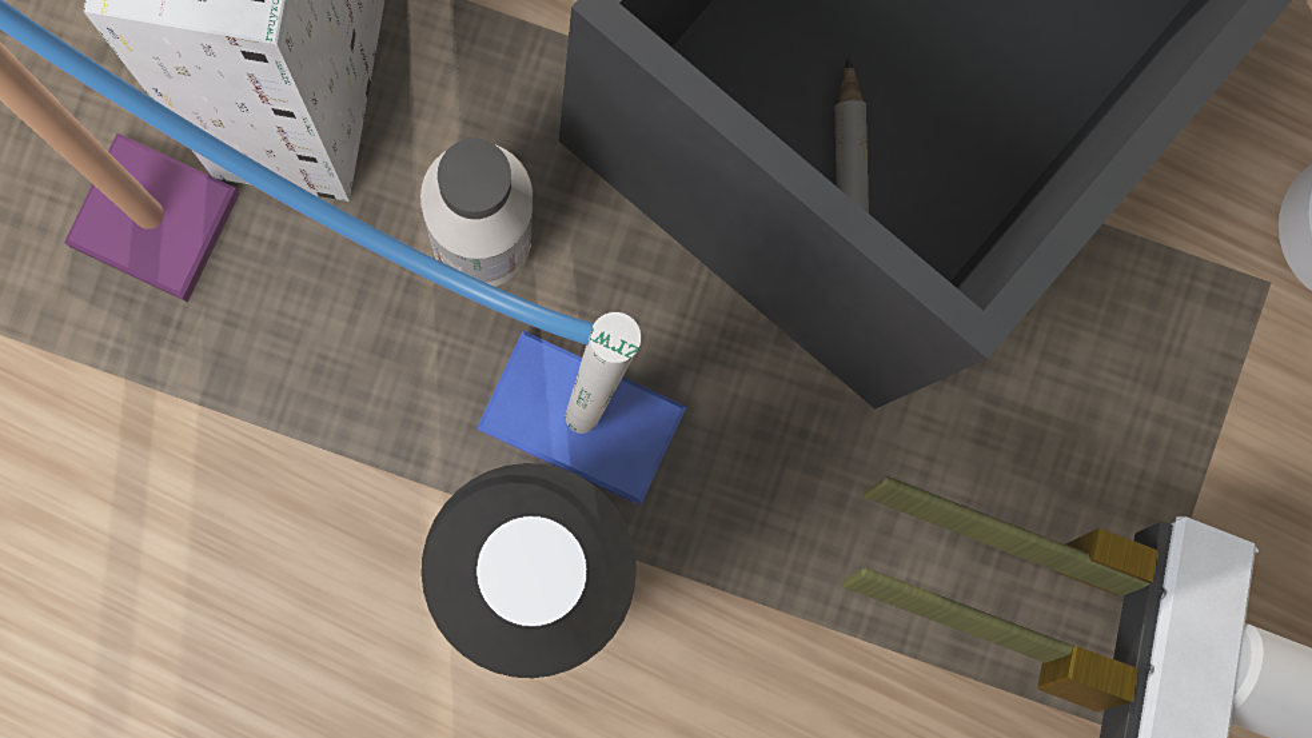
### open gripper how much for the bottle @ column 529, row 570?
approx. 7.4 centimeters

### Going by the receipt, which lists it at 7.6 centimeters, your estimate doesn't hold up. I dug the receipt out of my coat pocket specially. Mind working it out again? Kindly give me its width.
7.6 centimeters

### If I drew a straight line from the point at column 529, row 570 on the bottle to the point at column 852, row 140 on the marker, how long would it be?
approx. 39.3 centimeters

